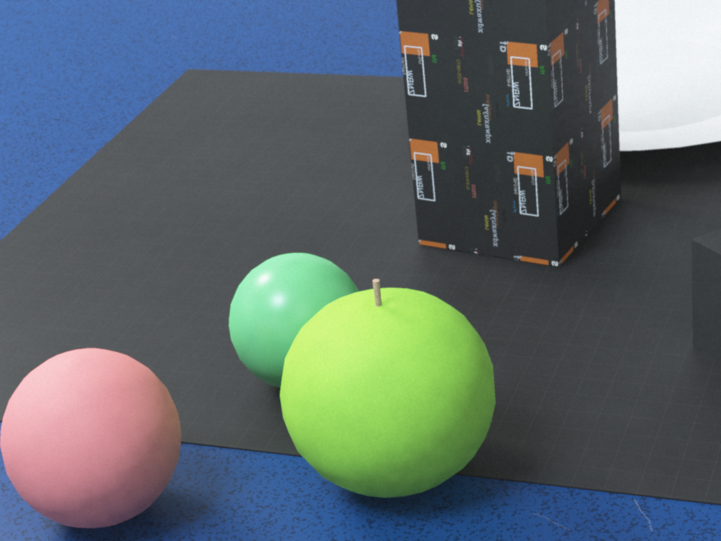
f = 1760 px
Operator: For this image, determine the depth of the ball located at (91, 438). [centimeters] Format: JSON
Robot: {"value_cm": 62.3}
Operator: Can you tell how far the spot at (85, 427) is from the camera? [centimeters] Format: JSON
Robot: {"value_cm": 62.4}
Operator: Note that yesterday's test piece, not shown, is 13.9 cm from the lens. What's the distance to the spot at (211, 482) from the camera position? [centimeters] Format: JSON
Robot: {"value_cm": 68.2}
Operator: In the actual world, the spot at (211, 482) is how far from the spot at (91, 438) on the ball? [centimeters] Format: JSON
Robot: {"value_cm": 7.3}
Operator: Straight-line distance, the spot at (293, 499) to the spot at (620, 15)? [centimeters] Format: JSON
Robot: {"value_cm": 49.7}
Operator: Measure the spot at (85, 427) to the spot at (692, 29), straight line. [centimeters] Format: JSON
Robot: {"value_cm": 54.5}
